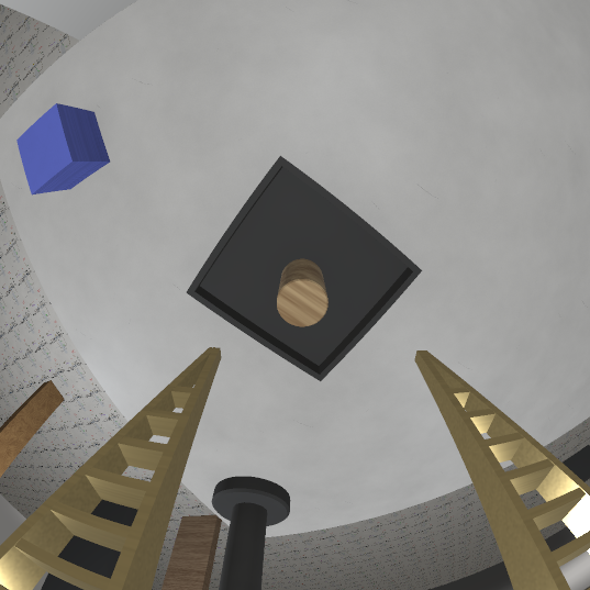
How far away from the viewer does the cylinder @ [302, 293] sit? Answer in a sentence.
The range from the camera to the cylinder @ [302, 293] is 6.7 inches.
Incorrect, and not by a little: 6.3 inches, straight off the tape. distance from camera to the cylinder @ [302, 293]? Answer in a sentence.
The depth of the cylinder @ [302, 293] is 6.3 inches.
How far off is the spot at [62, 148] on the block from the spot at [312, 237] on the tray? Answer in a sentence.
In the real scene, the spot at [312, 237] on the tray and the spot at [62, 148] on the block are separated by 6.6 inches, point to point.
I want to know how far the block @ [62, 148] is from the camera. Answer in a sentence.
The distance from the camera to the block @ [62, 148] is 5.3 inches.
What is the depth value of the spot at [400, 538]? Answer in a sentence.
The spot at [400, 538] has a depth from the camera of 62.9 inches.
